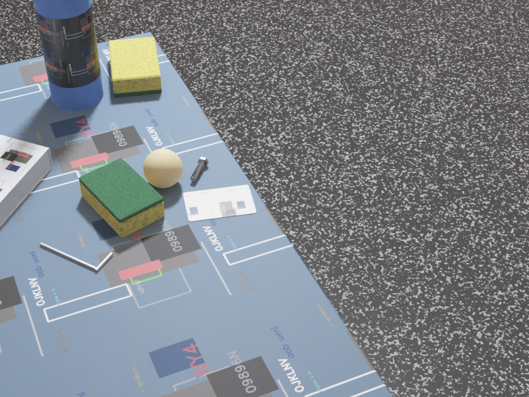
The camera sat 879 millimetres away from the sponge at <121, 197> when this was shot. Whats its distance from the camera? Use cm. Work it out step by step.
Depth ≈ 87.9 cm (your figure)
No estimate is needed, so the answer is 87.9 cm.
